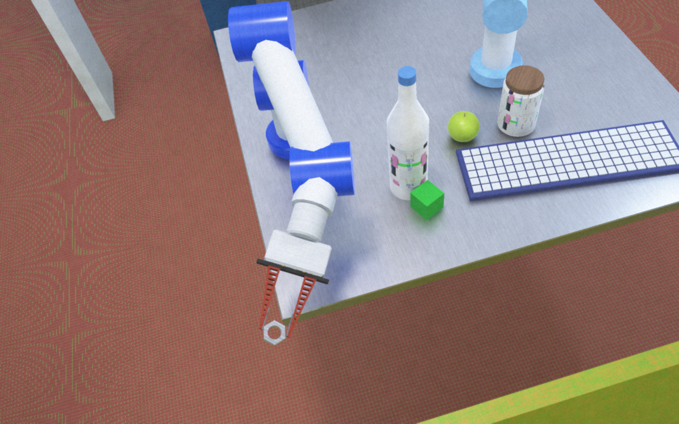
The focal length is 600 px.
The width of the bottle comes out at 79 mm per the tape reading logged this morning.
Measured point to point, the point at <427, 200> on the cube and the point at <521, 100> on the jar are 303 mm apart.
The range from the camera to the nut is 985 mm.
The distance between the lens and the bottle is 1151 mm.
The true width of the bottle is 79 mm.
